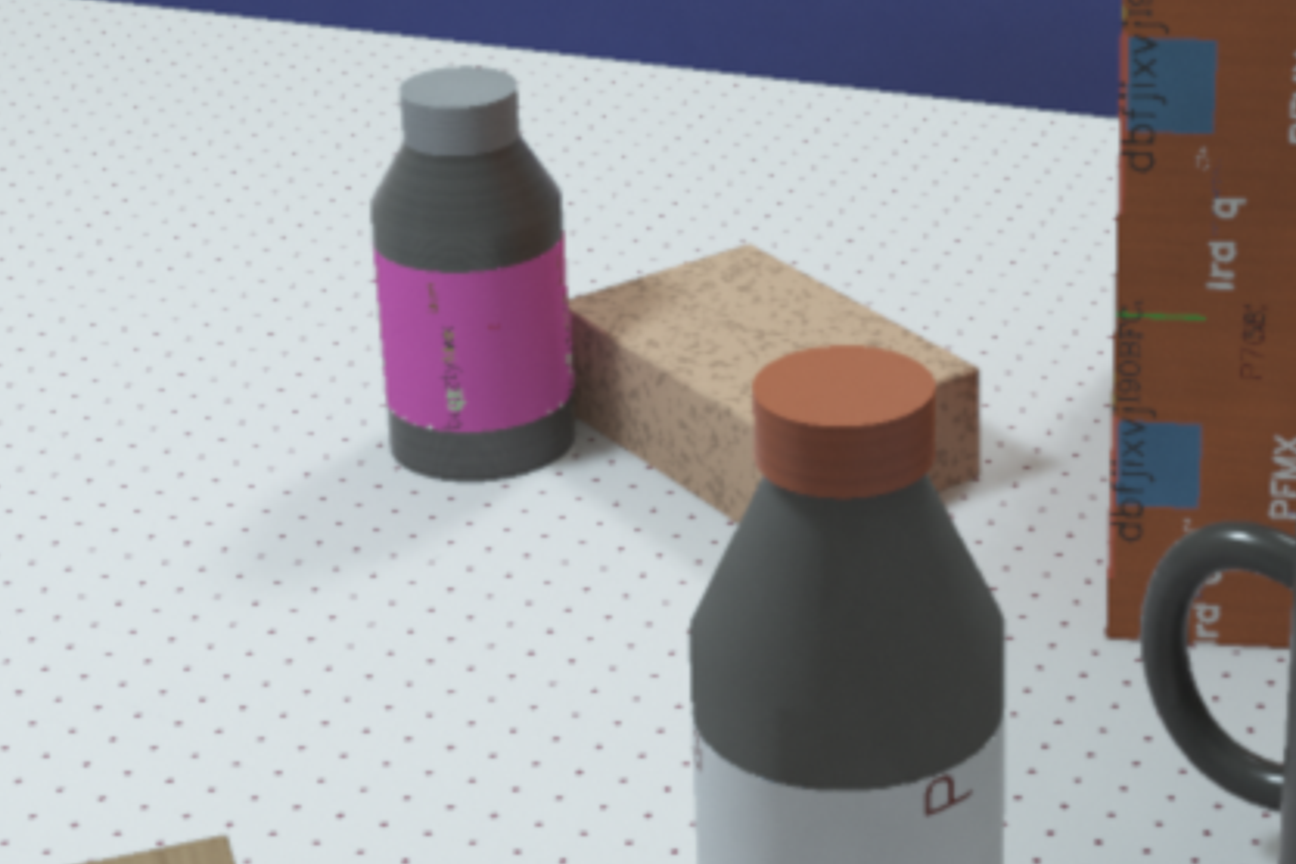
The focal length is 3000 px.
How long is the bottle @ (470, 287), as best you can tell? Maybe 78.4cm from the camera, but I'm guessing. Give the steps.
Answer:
Distance from the camera ≈ 77.3 cm
Edge pixels: (457, 66), (483, 479)
Apparent size = √((483 − 457)² + (479 − 66)²) = 414 px
Actual size = distance from the camera × apparent size ÷ focal length = 77.3 × 414 ÷ 3000 = 10.7 cm
